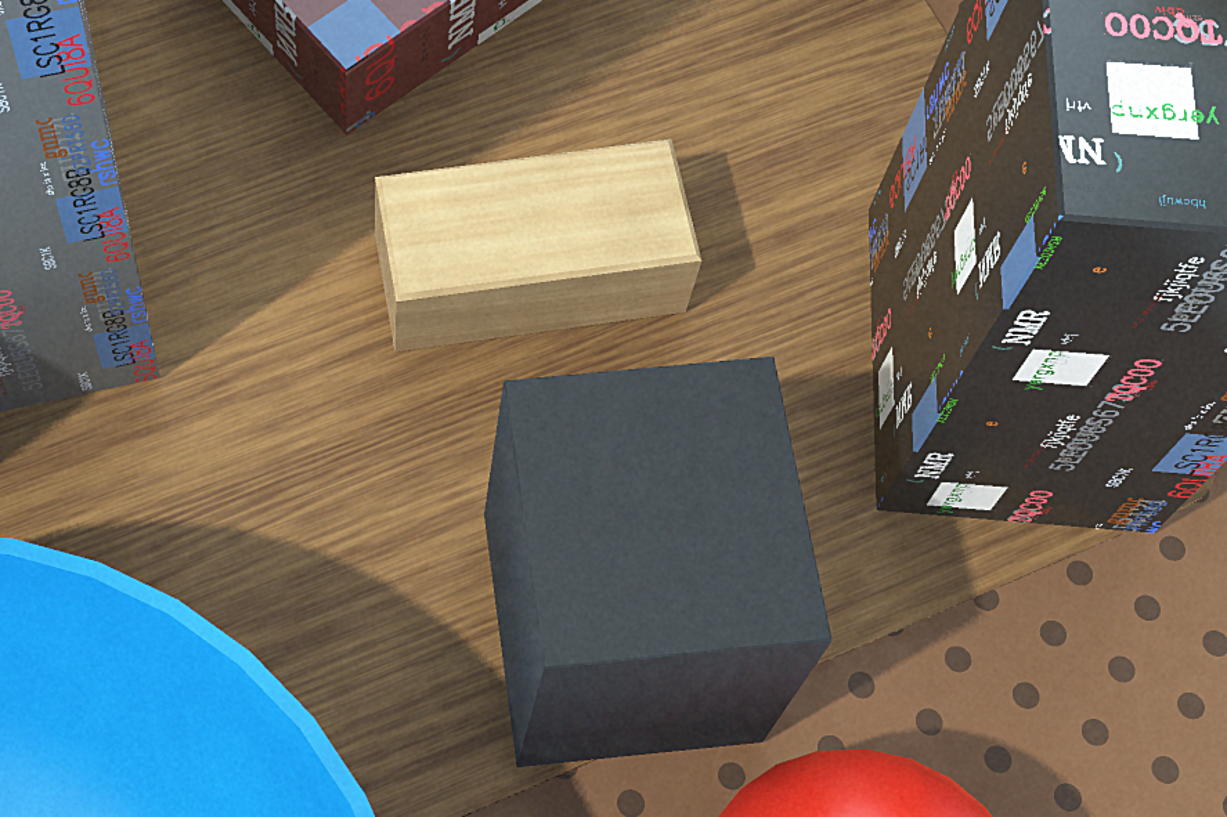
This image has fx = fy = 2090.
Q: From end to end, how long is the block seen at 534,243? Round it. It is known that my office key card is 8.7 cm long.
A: 7 cm
